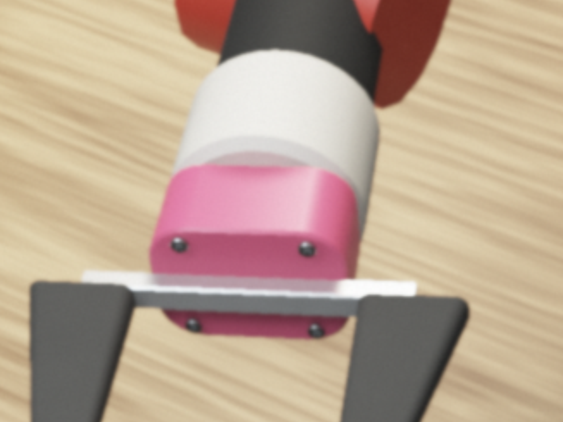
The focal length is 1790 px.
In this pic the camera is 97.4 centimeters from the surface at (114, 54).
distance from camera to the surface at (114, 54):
97.4 centimeters
